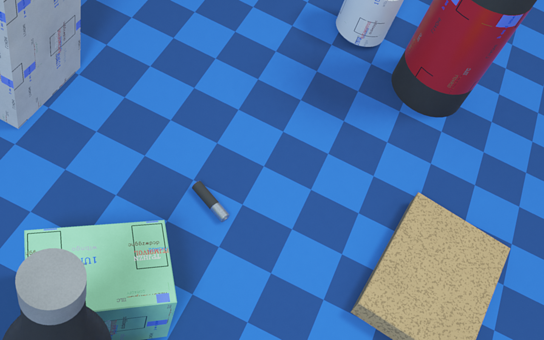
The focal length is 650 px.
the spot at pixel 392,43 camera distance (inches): 31.4
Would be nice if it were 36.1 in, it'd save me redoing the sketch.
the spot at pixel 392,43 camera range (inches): 31.4
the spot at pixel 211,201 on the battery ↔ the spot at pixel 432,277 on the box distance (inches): 8.4
